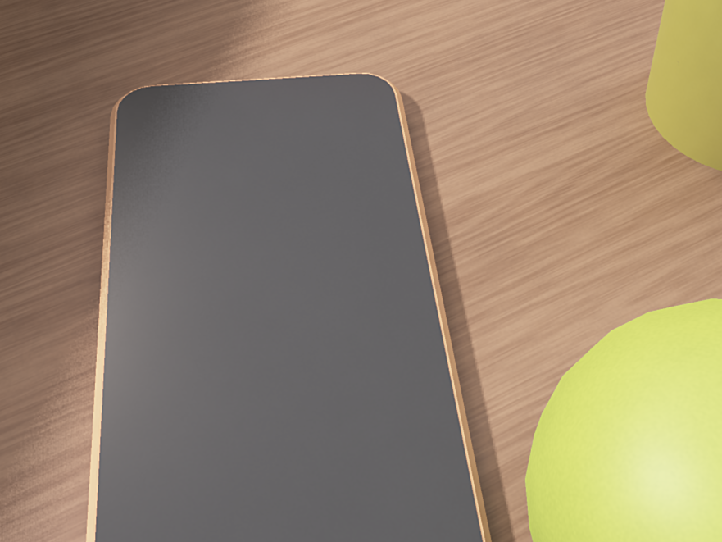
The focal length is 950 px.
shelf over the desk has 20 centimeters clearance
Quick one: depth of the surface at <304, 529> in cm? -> 18 centimeters
